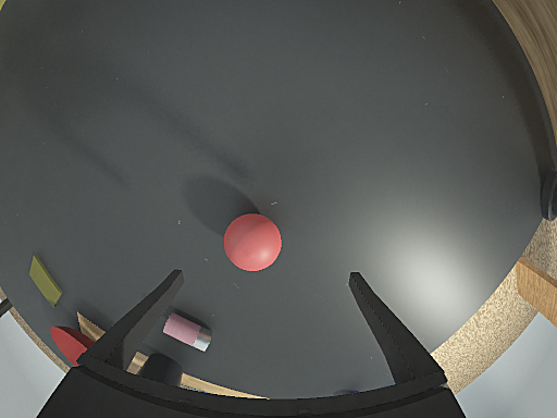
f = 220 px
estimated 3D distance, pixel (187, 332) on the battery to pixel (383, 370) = 11 in
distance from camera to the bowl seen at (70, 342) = 9 in
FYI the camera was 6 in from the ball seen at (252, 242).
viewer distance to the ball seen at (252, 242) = 6 in
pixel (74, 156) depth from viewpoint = 7 in
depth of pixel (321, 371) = 10 in
